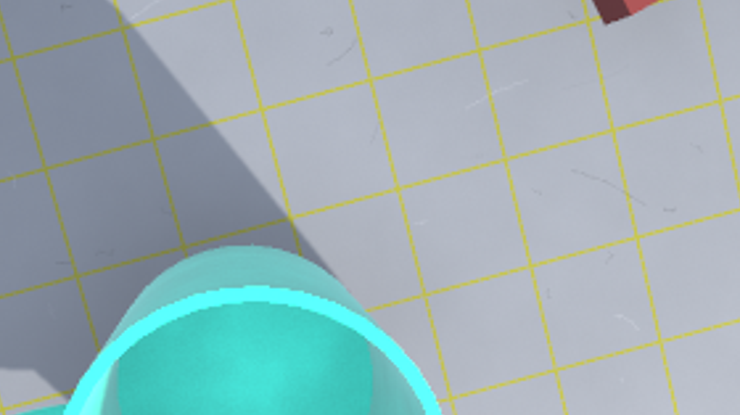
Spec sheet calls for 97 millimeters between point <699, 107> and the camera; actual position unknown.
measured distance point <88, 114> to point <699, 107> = 186 millimeters
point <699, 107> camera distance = 312 millimeters
